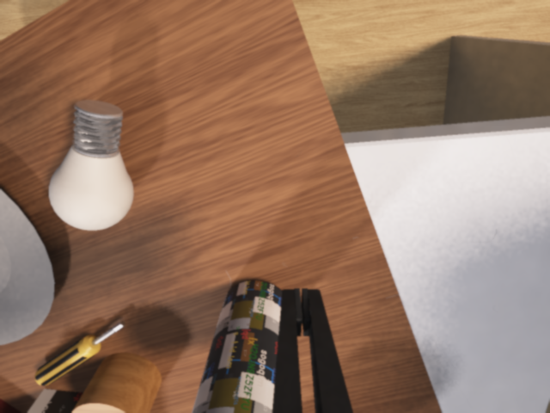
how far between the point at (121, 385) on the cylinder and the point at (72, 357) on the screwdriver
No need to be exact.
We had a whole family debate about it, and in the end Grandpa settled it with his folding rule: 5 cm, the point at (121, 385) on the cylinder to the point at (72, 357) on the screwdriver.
5 cm
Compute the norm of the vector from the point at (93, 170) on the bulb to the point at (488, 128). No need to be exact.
~24 cm
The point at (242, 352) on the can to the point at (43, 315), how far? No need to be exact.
~18 cm
